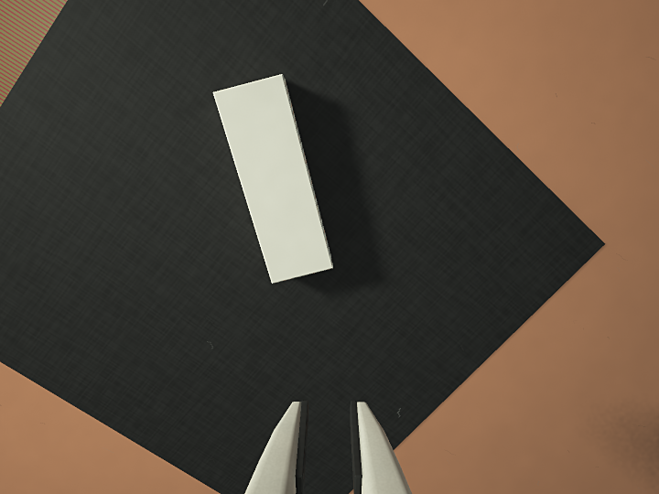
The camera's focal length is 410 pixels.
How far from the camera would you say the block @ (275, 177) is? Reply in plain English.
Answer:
That's 24 centimeters.
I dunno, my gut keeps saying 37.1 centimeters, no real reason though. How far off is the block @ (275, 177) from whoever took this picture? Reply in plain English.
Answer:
I'd say 24 centimeters.
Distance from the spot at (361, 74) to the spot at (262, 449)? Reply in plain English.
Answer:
Looks like 28.2 centimeters.
